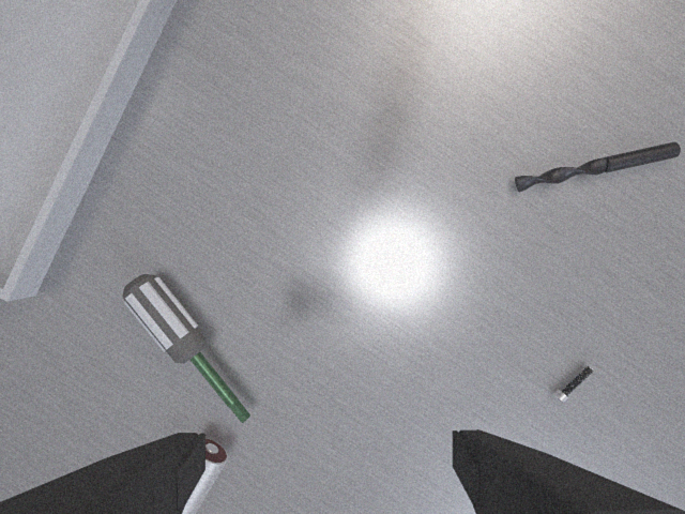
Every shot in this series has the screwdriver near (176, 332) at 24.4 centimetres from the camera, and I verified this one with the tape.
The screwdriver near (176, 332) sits 24.4 centimetres from the camera.
